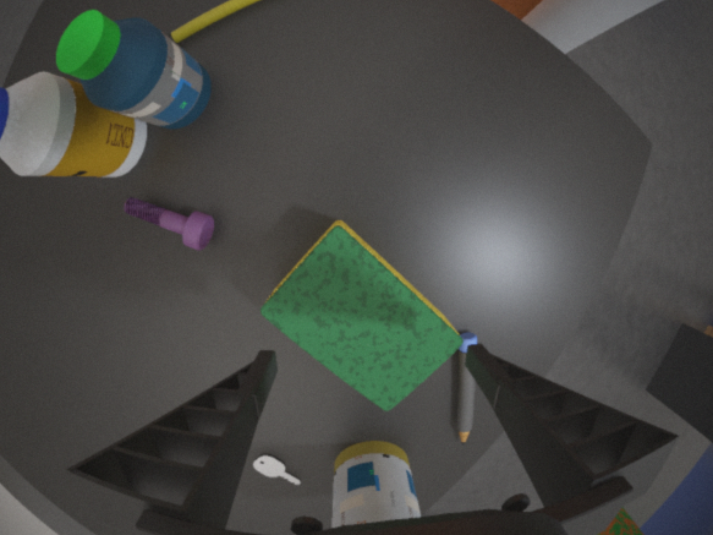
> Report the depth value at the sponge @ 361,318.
approximately 17.1 cm
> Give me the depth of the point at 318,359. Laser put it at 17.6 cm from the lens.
17.6 cm
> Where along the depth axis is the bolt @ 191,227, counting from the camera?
approximately 17.5 cm
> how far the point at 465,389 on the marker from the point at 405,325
approximately 9 cm
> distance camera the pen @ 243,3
approximately 15.7 cm
